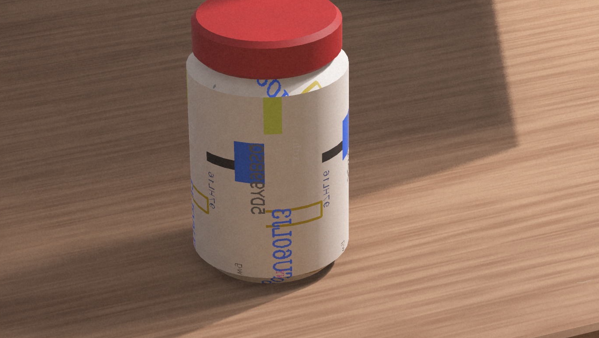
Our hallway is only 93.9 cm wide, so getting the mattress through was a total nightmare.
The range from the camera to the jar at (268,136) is 69.2 cm.
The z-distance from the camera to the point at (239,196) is 70.6 cm.
